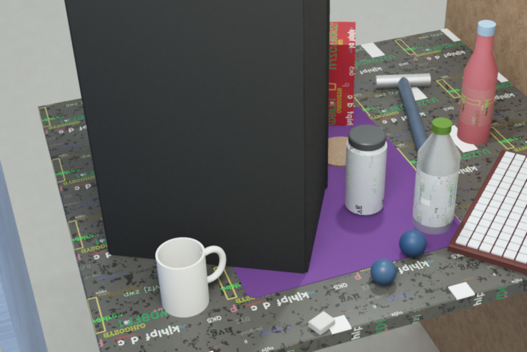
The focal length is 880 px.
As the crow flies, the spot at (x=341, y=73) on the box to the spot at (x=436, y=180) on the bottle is 0.36m.
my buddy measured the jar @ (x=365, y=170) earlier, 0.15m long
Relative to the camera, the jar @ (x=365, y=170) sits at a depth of 1.39m.
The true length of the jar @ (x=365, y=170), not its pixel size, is 0.15m.
